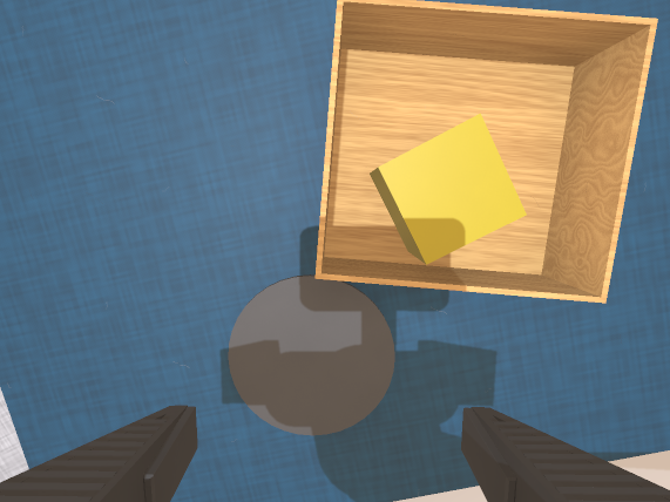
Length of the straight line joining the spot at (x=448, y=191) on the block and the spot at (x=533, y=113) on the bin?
Roughly 3.6 inches.
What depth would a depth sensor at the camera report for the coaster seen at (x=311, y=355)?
Roughly 10.4 inches.
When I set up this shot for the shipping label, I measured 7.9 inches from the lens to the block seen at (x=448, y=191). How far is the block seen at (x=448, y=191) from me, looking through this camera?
7.9 inches.
